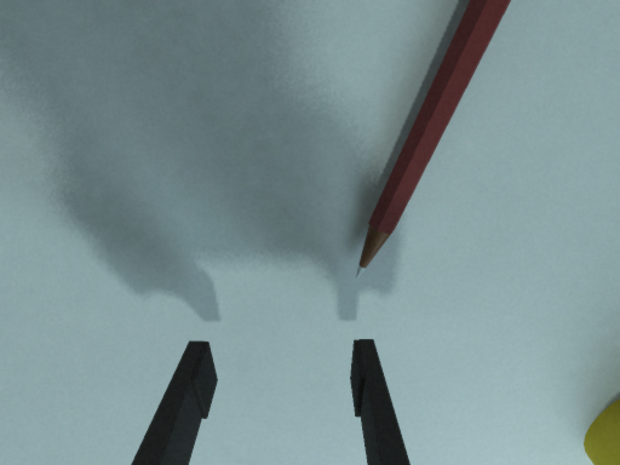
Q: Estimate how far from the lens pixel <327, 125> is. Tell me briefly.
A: Somewhere near 9.9 centimetres.
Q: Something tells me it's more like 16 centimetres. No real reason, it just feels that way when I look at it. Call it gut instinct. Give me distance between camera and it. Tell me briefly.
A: Somewhere near 9.9 centimetres.
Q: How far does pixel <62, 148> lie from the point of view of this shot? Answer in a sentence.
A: That's 10.2 centimetres.
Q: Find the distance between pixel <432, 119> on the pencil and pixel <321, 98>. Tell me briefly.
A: ~3.3 centimetres
